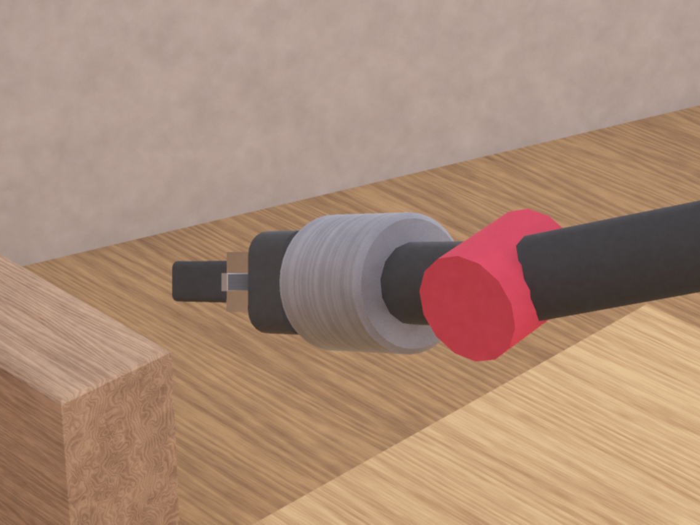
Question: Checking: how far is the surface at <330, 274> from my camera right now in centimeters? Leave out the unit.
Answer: 116.1

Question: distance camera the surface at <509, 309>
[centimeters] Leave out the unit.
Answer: 107

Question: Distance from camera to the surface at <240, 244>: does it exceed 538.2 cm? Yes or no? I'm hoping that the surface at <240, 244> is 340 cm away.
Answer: no

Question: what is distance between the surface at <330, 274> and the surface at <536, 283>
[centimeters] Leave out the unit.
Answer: 13

